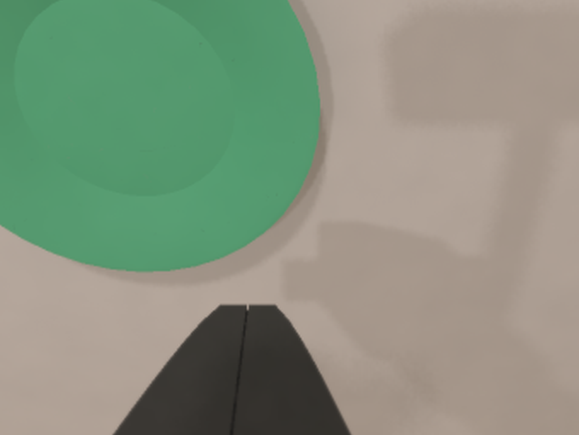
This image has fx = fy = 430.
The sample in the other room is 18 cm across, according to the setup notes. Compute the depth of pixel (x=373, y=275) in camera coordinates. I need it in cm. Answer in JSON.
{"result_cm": 26.6}

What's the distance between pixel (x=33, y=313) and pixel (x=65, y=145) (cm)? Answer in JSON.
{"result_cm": 13.2}

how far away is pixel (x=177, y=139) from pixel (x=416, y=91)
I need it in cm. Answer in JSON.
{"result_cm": 11.3}

